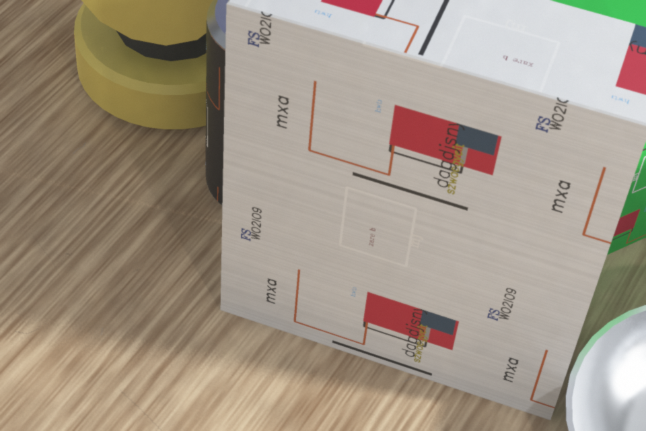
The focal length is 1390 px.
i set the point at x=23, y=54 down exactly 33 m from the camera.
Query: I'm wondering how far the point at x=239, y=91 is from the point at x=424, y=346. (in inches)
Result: 6.5 inches
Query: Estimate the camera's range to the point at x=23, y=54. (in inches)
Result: I think there's been a mix-up: it looks like 32.8 inches, not 33 m.
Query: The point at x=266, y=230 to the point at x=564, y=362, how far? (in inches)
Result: 6 inches
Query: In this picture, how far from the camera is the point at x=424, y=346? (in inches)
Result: 26.6 inches
